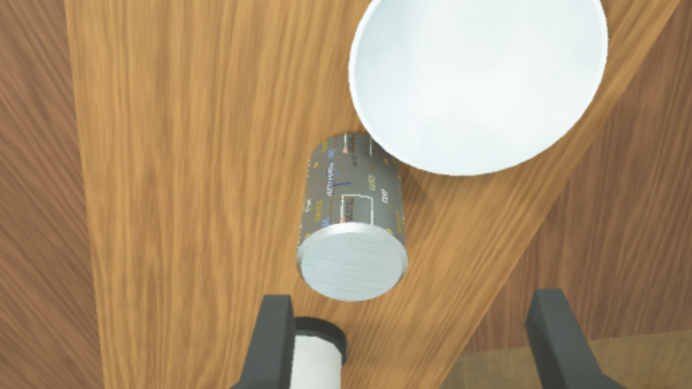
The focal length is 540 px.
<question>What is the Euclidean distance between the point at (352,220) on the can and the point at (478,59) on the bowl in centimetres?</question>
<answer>14.5 cm</answer>
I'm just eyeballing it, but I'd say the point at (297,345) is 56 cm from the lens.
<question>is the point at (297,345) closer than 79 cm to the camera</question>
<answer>Yes</answer>
